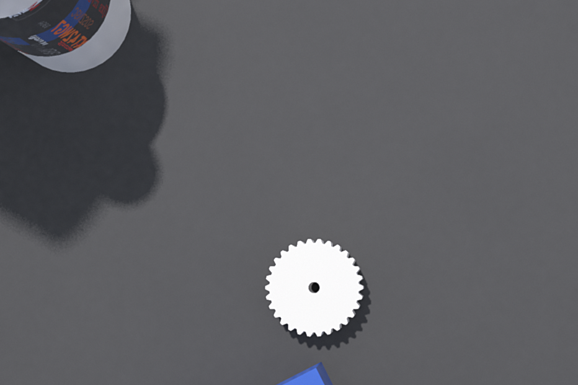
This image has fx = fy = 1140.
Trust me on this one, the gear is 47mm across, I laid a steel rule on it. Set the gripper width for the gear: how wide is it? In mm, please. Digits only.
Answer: 47
